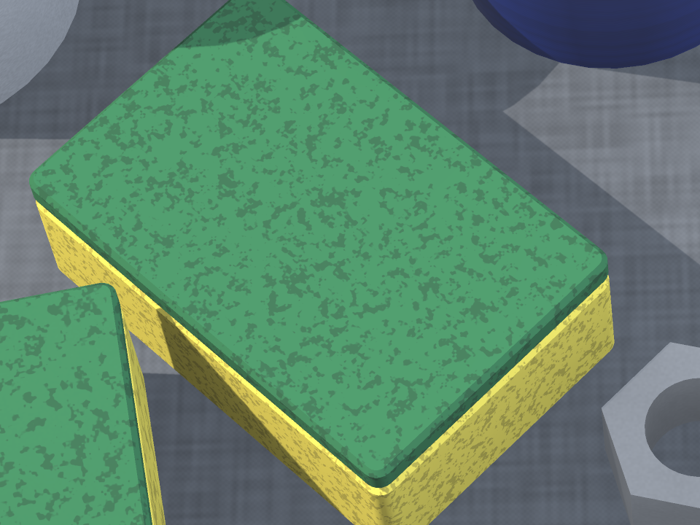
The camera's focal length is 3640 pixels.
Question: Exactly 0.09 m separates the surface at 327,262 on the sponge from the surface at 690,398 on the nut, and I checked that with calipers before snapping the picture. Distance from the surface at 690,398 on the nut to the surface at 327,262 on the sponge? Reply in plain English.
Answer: The surface at 327,262 on the sponge and the surface at 690,398 on the nut are 0.09 m apart.

